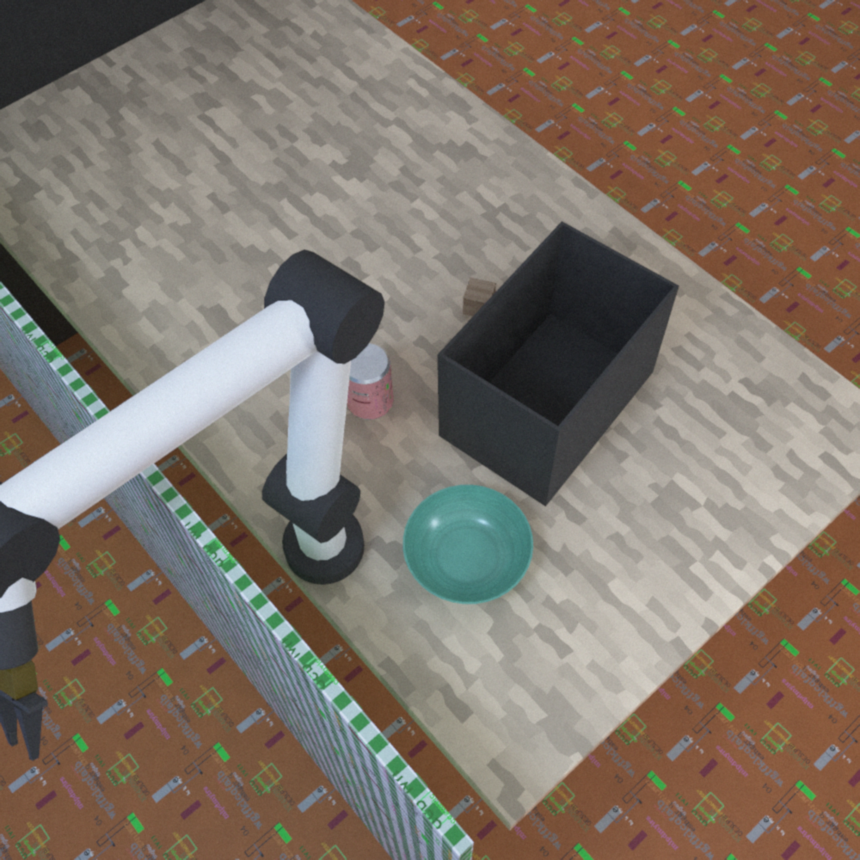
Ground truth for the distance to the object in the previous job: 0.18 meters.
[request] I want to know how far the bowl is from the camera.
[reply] 1.5 meters.
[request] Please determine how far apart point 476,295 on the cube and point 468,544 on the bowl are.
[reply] 0.42 meters.
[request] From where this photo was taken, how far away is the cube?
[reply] 1.68 meters.
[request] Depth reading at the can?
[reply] 1.52 meters.
